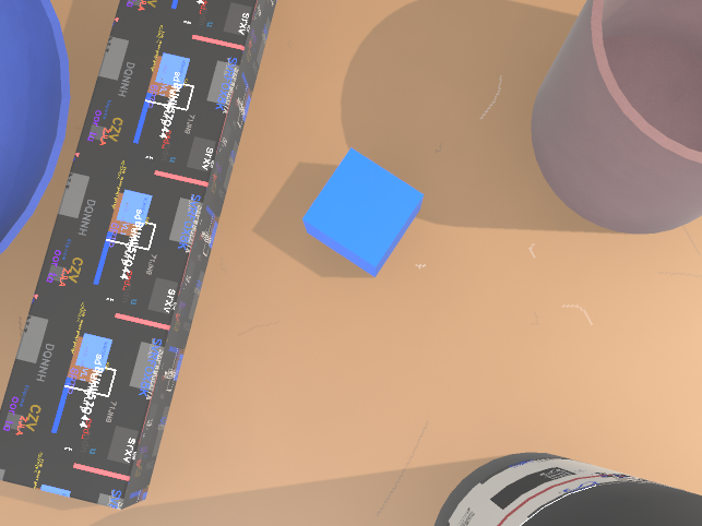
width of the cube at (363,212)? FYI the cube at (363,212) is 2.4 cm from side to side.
2.4 cm.

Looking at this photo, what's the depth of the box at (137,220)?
26.9 cm.

